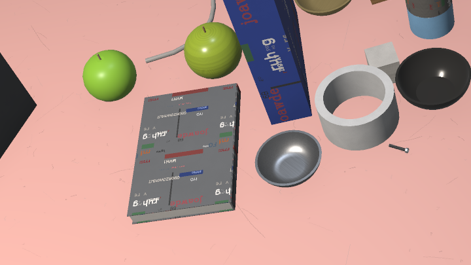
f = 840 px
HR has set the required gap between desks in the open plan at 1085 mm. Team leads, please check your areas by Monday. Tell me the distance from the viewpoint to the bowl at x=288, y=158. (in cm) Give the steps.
Real span ~ 7.9 cm
Opposite edges: (255, 159), (320, 159)
Apparent span = 320 - 255 = 65 px
Distance = focal length * real span / apparent span = 840 * 7.9 / 65 = 102.1 cm
